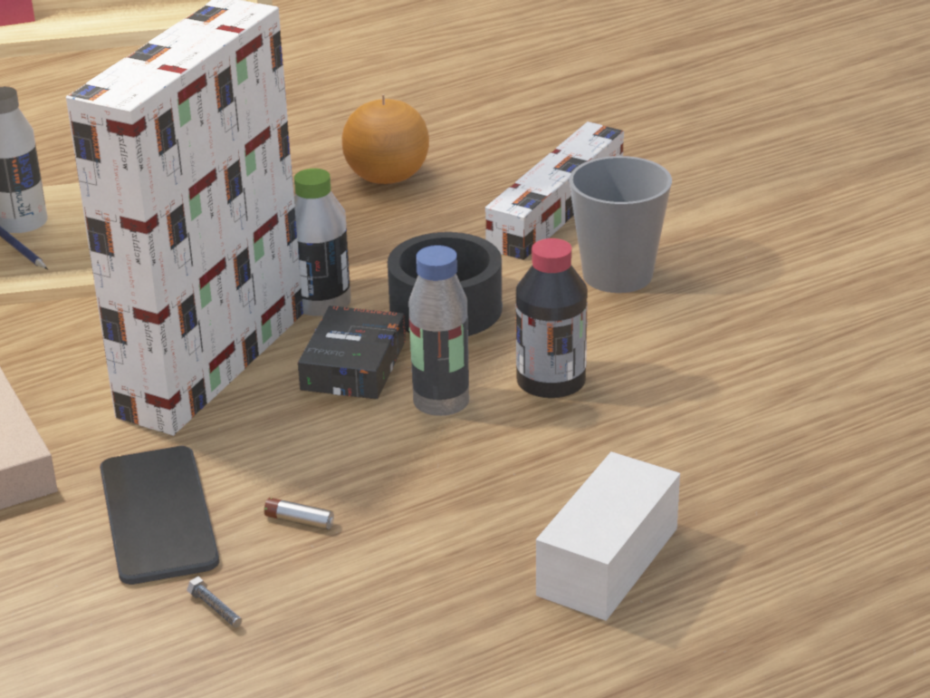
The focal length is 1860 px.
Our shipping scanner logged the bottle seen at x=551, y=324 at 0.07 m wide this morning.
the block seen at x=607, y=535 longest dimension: 0.16 m.
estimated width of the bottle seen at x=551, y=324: 0.07 m.
